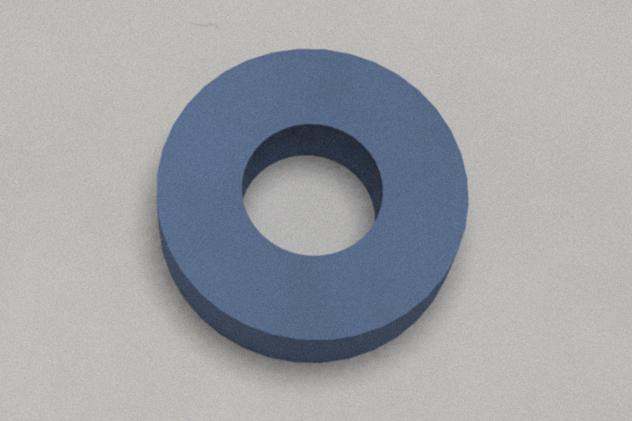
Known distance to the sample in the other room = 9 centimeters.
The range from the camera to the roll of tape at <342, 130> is 36 centimeters.
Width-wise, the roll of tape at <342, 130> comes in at 7 centimeters.
